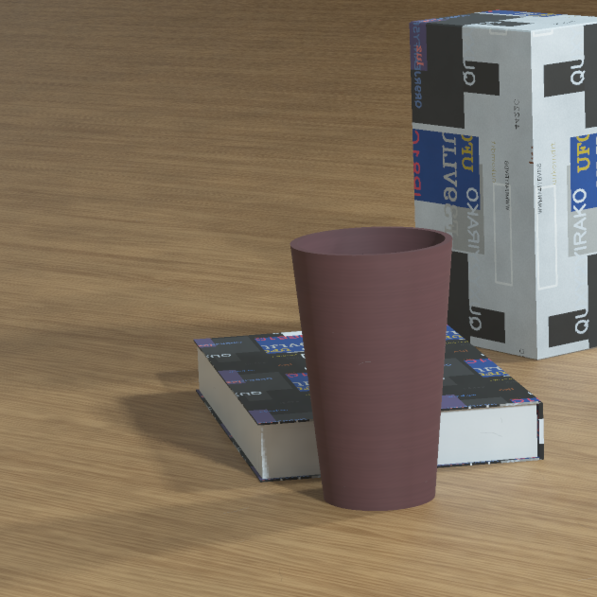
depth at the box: 1.51 m.
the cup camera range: 1.23 m.
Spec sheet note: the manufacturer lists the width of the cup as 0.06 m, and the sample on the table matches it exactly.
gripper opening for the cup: 0.06 m.
